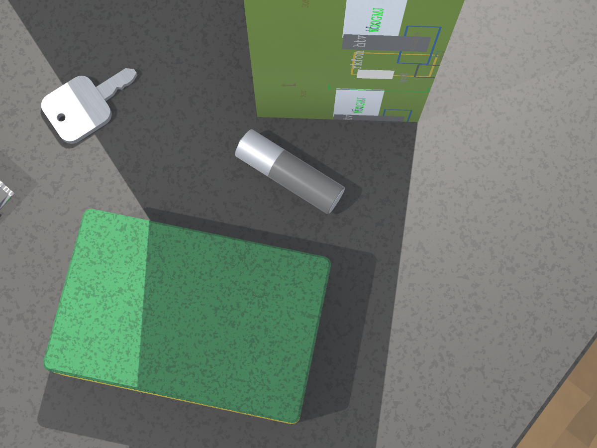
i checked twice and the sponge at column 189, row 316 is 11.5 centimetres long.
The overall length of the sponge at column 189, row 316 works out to 11.5 centimetres.
